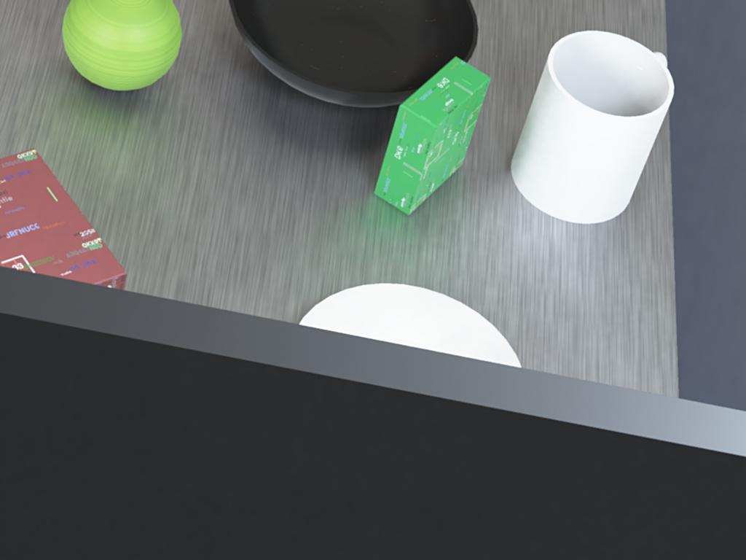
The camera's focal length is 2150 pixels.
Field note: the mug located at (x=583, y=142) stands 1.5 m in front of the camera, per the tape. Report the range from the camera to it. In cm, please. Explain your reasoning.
Depth = 150.0 cm (as stated)
No estimate is needed, so the answer is 150.0 cm.
